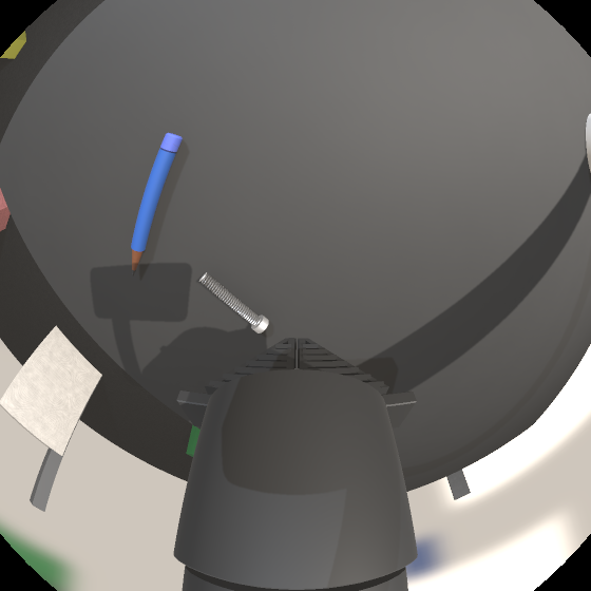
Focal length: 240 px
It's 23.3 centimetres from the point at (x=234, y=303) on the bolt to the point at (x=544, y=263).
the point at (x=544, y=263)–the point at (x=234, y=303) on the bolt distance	23.3 centimetres
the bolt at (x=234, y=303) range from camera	11.3 centimetres
